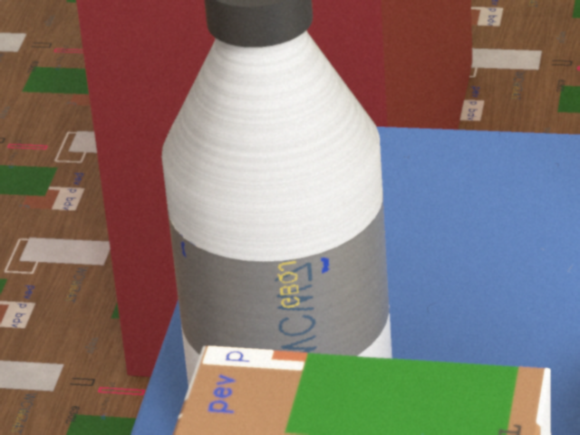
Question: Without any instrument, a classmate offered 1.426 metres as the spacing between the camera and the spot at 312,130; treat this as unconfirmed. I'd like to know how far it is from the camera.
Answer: about 0.672 metres

